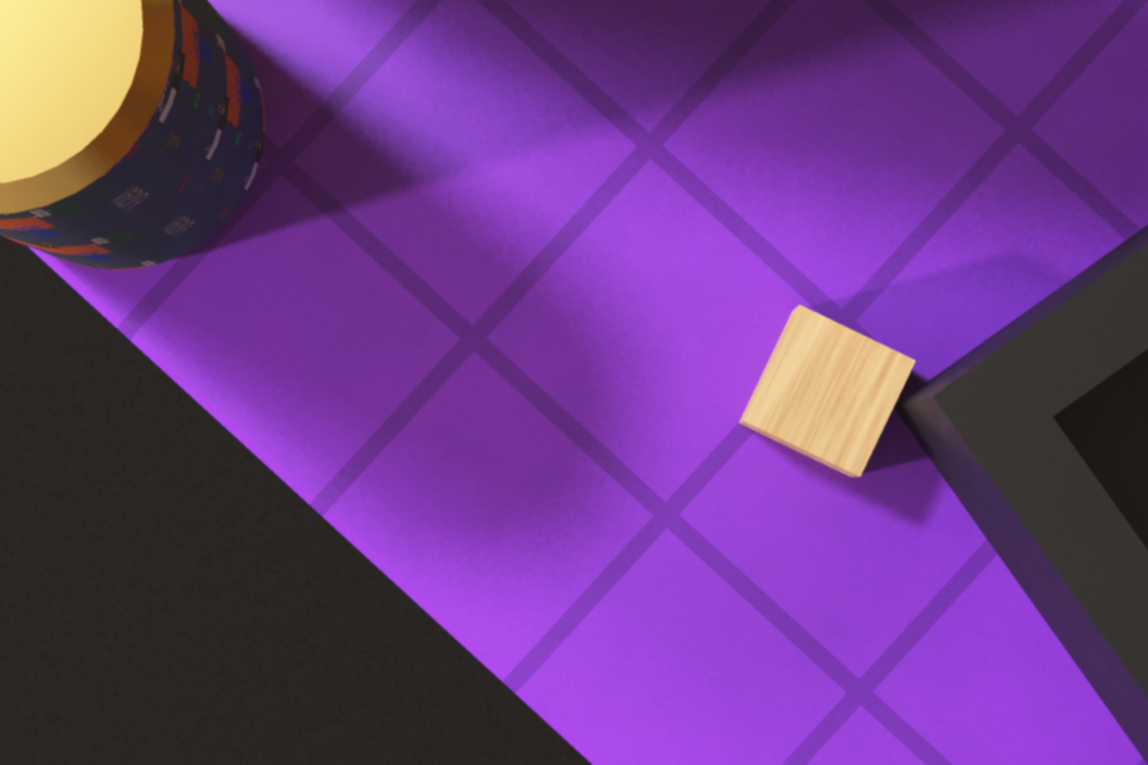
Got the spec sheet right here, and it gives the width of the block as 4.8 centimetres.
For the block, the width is 4.8 centimetres.
